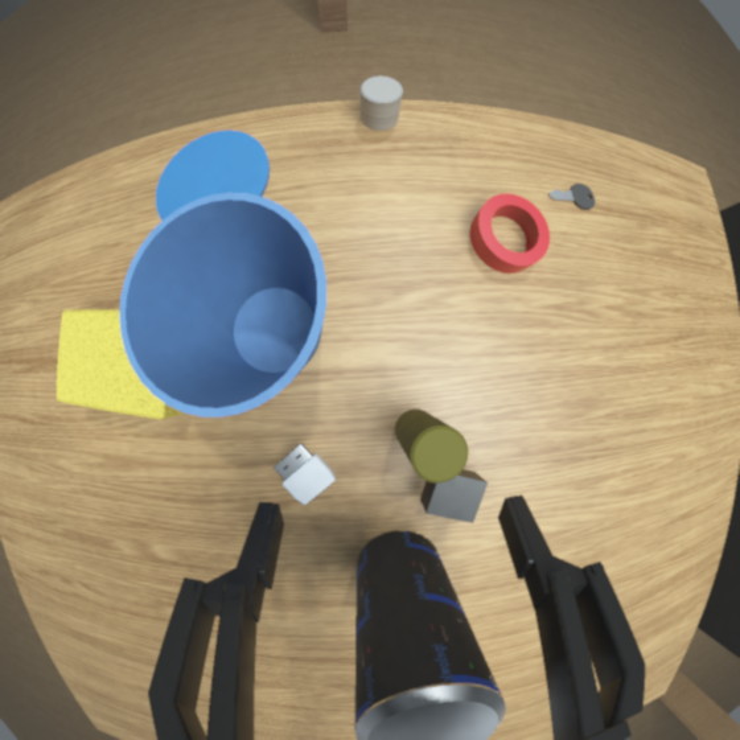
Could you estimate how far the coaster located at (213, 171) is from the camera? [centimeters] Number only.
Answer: 20.3
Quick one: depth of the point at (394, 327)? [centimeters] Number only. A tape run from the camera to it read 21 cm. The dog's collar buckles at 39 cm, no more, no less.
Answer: 21
